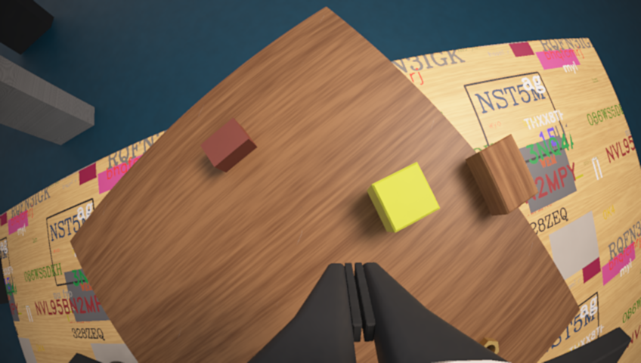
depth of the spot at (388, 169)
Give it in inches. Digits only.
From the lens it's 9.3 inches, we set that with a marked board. 9.3
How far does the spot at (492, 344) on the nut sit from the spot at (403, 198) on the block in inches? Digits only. 6.4
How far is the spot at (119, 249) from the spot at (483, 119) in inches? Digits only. 15
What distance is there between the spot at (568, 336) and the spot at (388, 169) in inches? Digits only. 10.8
